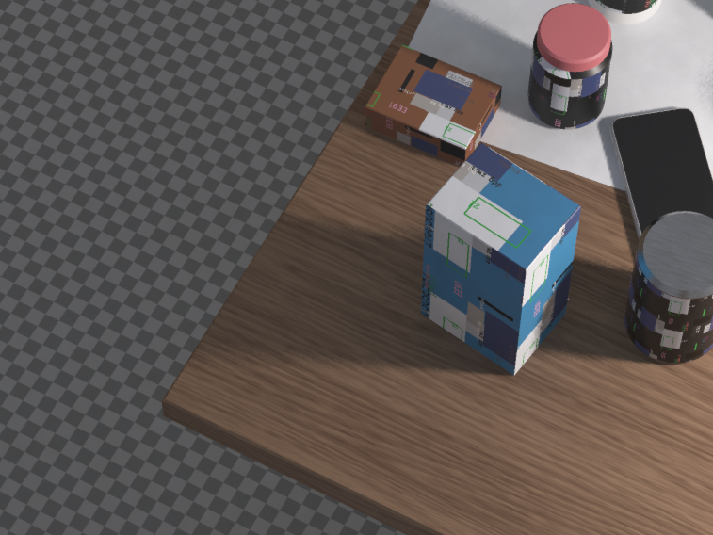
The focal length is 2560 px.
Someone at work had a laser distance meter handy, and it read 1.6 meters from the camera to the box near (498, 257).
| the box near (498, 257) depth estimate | 1.6 meters |
